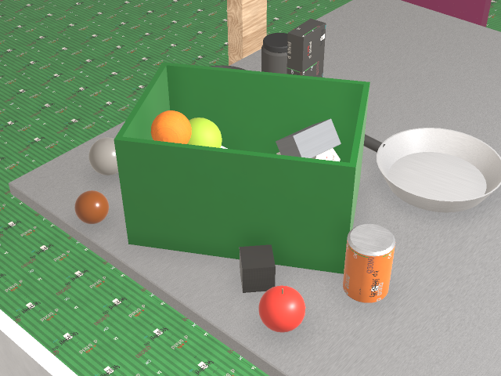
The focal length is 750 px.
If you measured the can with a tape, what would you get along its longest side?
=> 5 in.
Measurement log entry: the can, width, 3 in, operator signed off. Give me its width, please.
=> 3 in.
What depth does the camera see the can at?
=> 49 in.
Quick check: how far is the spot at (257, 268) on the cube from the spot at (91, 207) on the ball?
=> 14 in.
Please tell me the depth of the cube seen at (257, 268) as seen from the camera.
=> 51 in.
